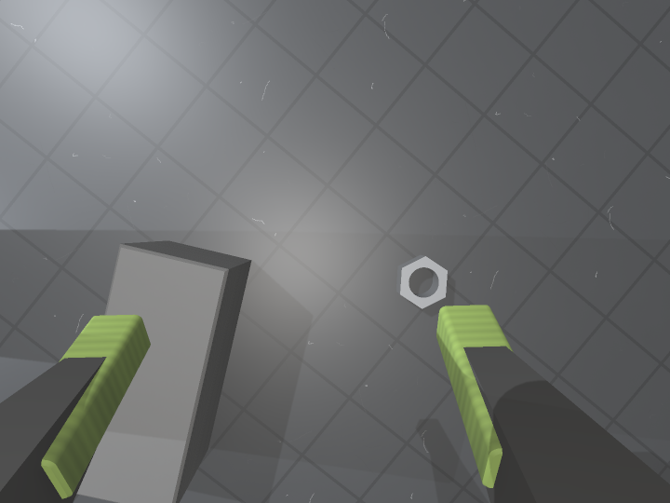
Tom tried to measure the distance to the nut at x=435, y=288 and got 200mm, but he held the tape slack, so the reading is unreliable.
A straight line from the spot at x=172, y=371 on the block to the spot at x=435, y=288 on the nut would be 143mm long.
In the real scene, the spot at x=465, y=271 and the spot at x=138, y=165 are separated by 200mm, point to point.
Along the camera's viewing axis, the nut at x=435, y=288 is 242mm out.
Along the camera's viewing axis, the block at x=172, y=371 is 189mm out.
